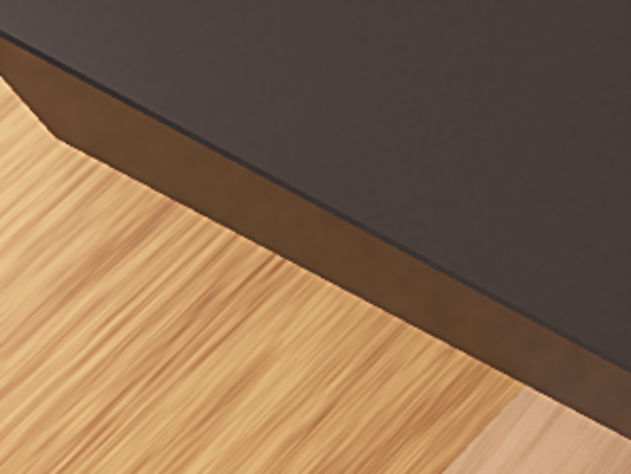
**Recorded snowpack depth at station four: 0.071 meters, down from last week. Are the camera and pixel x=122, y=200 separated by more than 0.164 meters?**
Yes.

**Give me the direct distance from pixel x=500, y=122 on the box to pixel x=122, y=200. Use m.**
0.108

